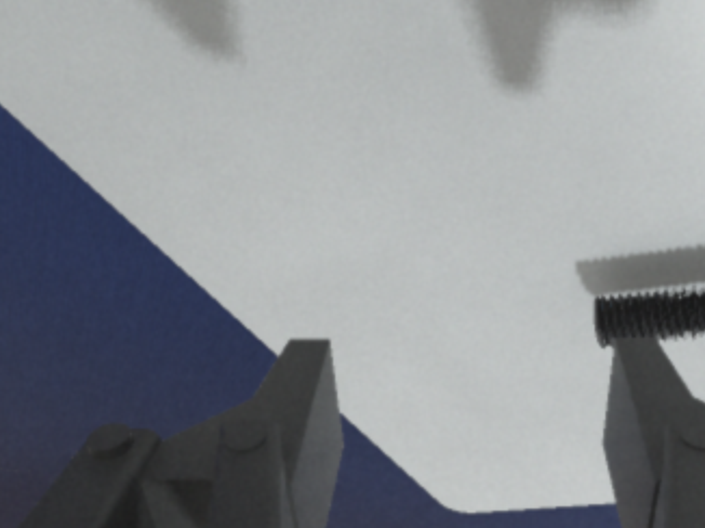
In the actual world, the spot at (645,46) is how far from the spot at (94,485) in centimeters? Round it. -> Measured point to point, the spot at (645,46) and the spot at (94,485) are 10 cm apart.
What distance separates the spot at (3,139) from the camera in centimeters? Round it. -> The depth of the spot at (3,139) is 17 cm.
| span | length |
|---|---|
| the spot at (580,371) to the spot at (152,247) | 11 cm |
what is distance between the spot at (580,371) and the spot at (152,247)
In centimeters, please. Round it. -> In the real scene, the spot at (580,371) and the spot at (152,247) are separated by 11 cm, point to point.
